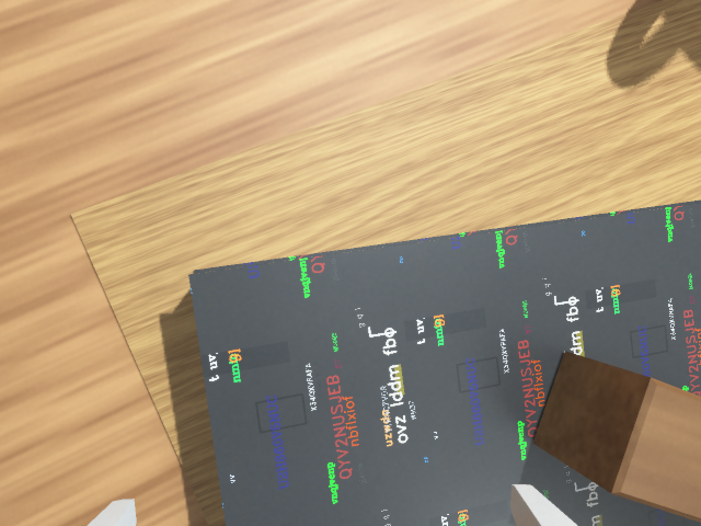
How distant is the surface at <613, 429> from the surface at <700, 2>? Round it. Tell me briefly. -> Around 7 in.
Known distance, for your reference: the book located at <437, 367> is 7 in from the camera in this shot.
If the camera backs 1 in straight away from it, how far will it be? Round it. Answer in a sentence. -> Going by the figure you gave, it's 8 in.
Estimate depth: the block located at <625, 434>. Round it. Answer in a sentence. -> The depth is 6 in.
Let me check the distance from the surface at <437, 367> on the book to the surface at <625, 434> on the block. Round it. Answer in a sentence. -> It comes to 2 in.
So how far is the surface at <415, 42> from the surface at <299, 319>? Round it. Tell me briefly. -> Straight line: 4 in.
